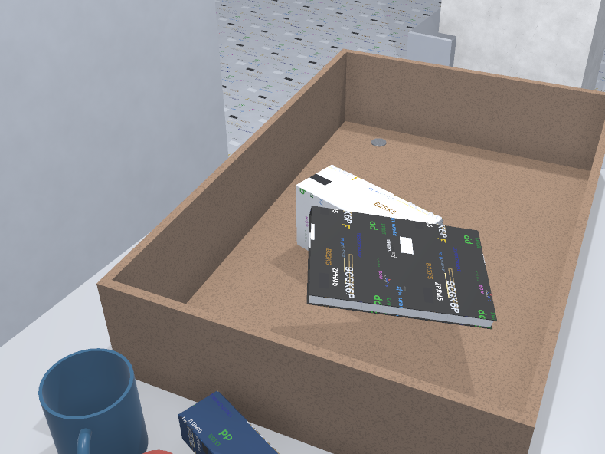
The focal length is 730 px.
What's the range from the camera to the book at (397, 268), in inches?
28.1 inches
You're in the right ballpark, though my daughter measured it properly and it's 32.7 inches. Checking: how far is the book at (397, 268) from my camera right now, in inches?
32.7 inches
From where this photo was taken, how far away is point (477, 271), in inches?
33.5 inches
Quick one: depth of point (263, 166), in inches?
42.4 inches
